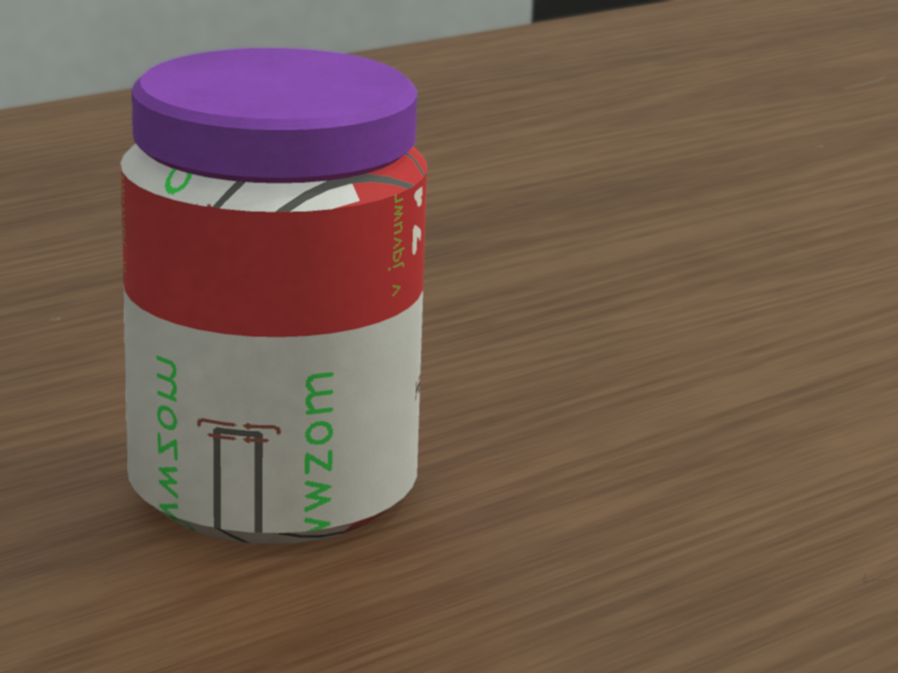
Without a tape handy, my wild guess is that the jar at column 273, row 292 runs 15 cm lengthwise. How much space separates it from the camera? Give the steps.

Real size ~ 12.1 cm
Opposite edges: (273, 48), (273, 543)
Size in pixels = 543 - 48 = 495 px
Focal length ~ 2180 px
Depth = focal length * real size / size in pixels = 2180 * 12.1 / 495 = 53.3 cm
